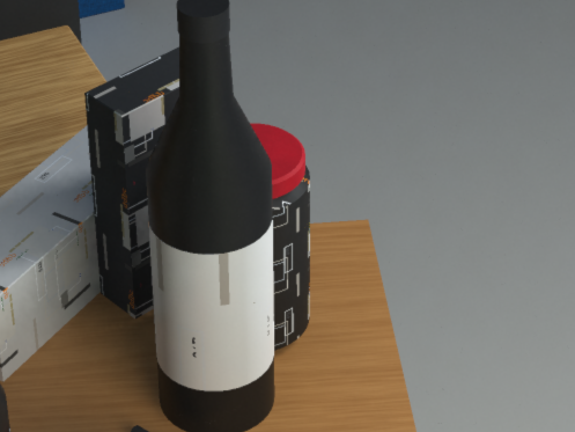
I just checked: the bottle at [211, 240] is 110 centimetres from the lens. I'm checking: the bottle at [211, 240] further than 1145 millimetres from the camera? no
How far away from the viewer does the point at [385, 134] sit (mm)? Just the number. 2755
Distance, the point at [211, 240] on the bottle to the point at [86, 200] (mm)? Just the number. 193
